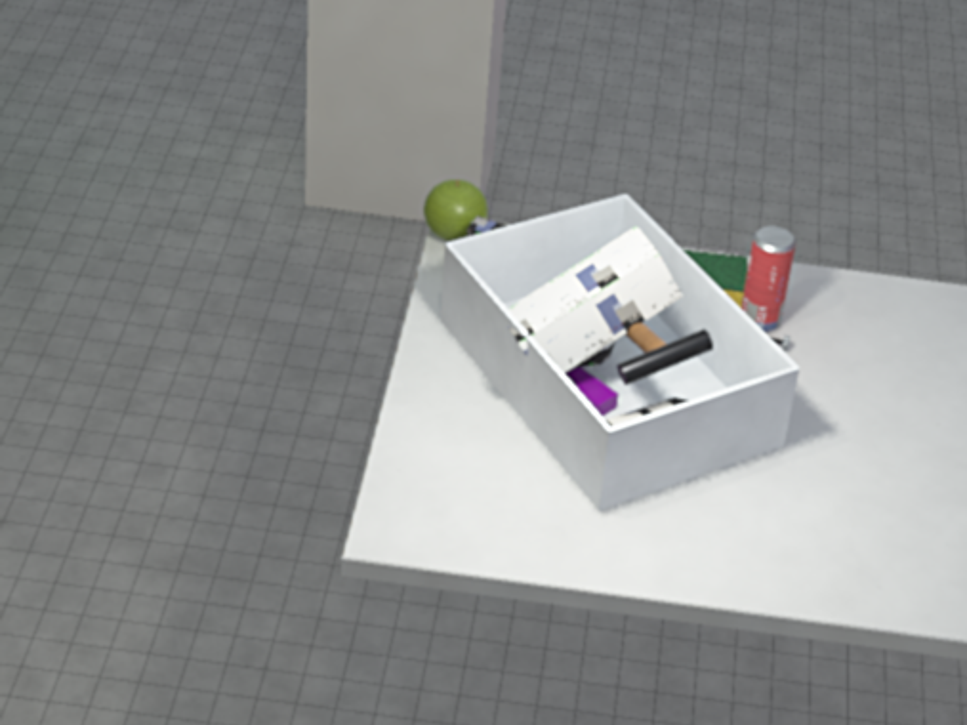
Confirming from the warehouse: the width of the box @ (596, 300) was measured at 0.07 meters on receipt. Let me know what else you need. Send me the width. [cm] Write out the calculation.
True size ≈ 7.0 cm (your figure)
No estimate is needed, so the answer is 7.0 cm.
